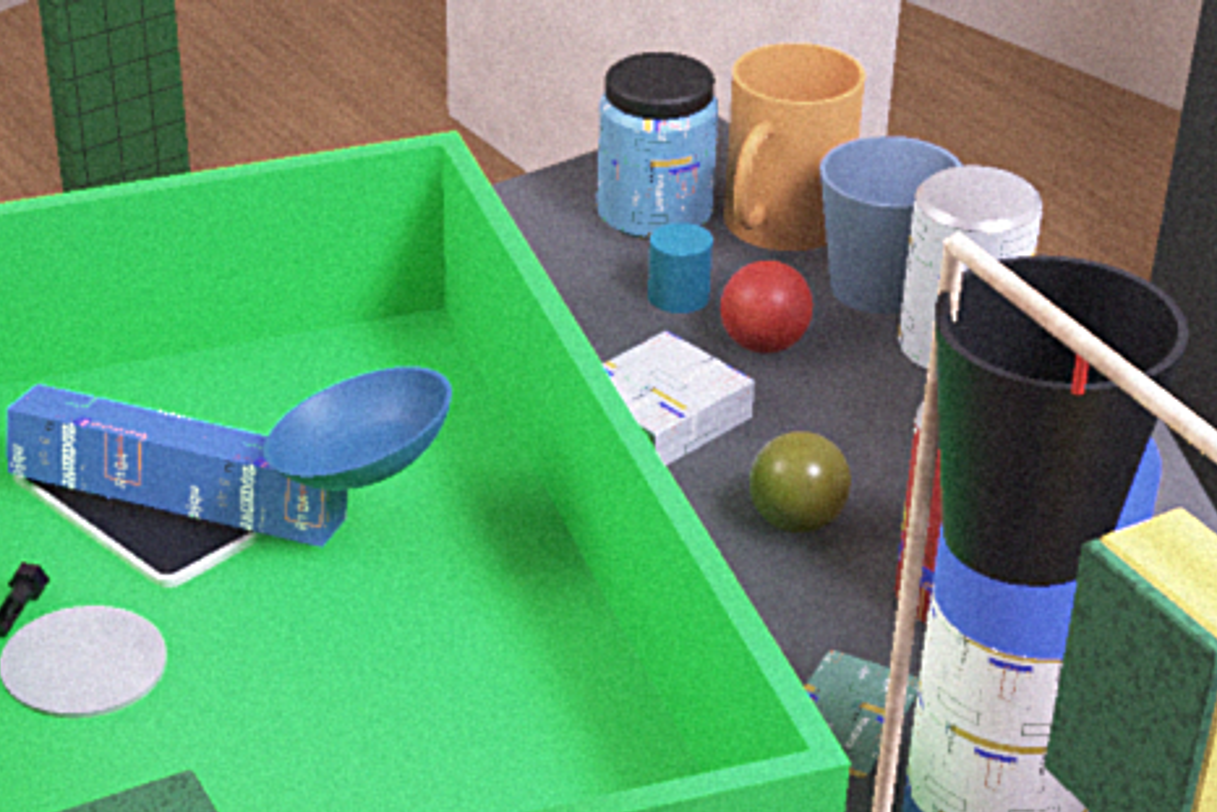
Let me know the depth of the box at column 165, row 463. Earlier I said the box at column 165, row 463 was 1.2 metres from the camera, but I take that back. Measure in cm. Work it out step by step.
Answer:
True size ≈ 20.1 cm
Edges: (8, 423), (346, 503)
Apparent size = √((346 - 8)² + (503 - 423)²) = 347 px
Focal length ≈ 2500 px
Depth = focal length × true size / apparent size = 2500 × 20.1 / 347 = 144.8 cm
